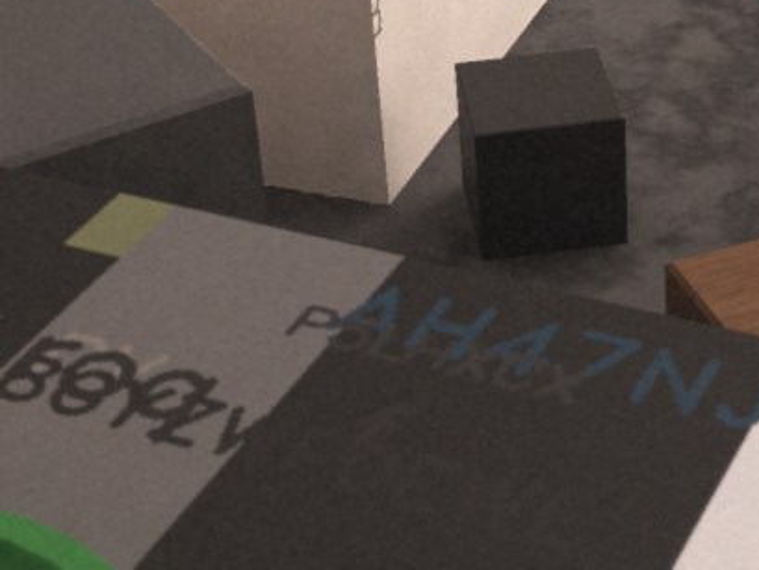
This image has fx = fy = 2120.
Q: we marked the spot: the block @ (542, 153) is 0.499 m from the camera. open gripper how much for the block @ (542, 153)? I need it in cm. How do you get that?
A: Depth = 49.9 cm (as stated)
Opposite edges: (462, 163), (624, 144)
Span in the image = √((624 - 462)² + (163 - 144)²) = 163 px
Actual span = depth · span in the image / focal length = 49.9 · 163 / 2120 = 3.8 cm
